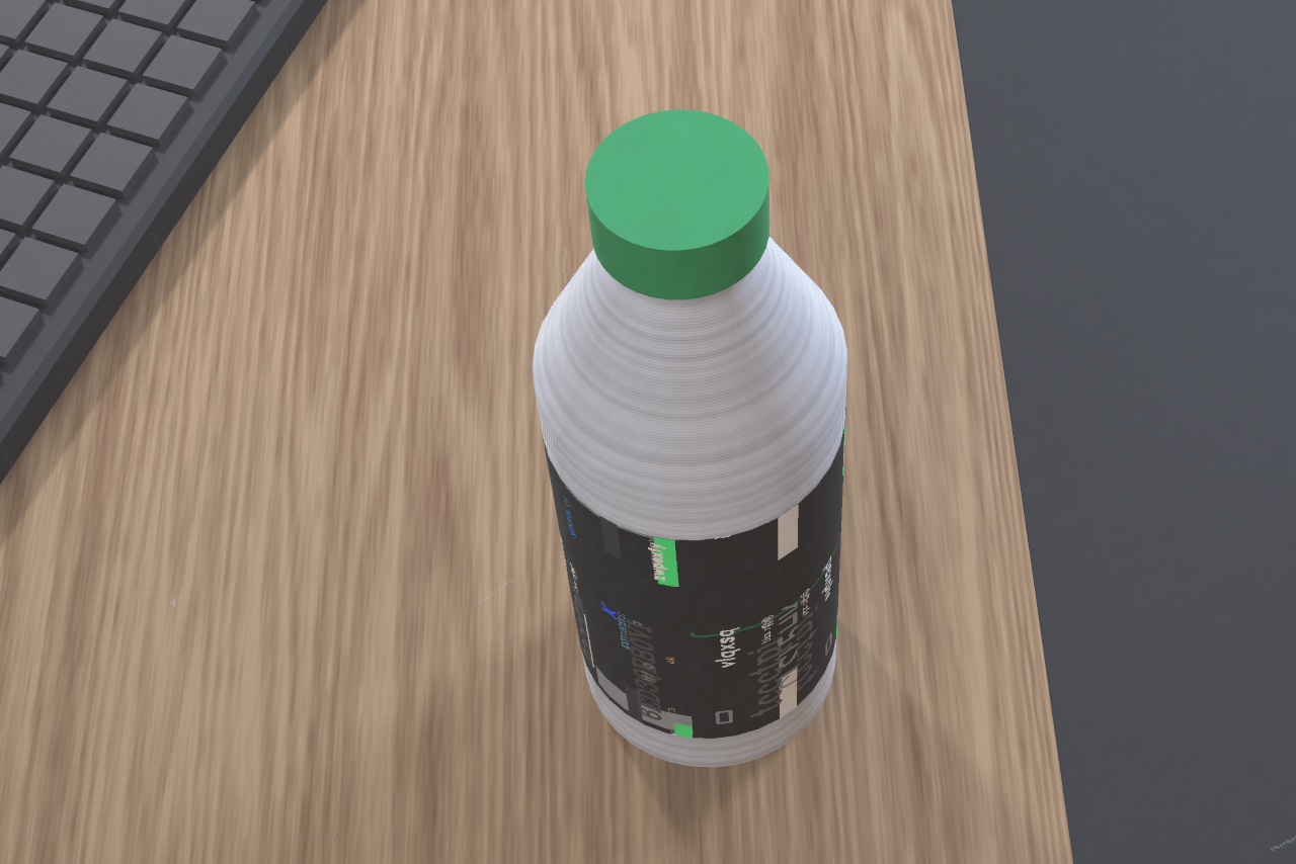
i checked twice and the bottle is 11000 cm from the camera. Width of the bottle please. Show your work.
11000 cm can't be right, so I'll go by the picture.
Distance ≈ 37.7 cm
Opposite edges: (543, 438), (844, 438)
Size in the image = 844 − 543 = 301 px
Focal length ≈ 2060 px
Actual size = distance × size in the image / focal length = 37.7 × 301 / 2060 = 5.5 cm
